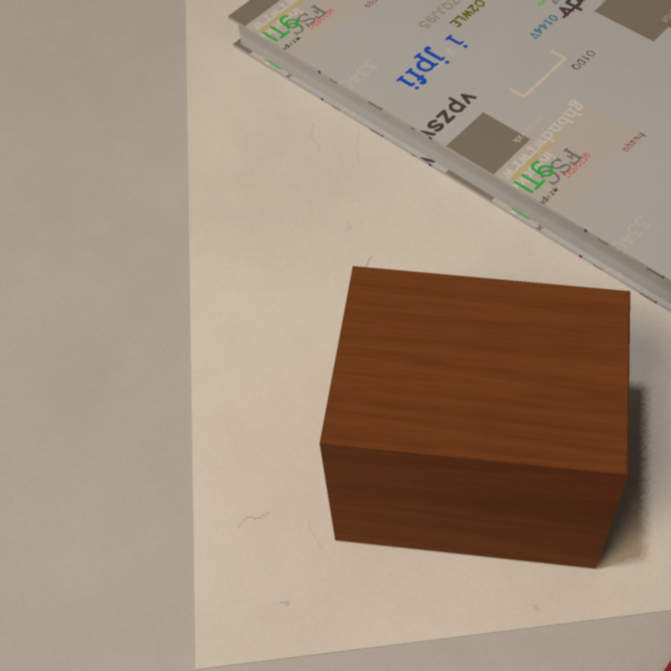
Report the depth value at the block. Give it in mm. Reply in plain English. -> It's about 207 mm away.
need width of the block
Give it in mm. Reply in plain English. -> I'd say 57 mm.
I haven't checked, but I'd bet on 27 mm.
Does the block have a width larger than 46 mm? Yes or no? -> Yes.
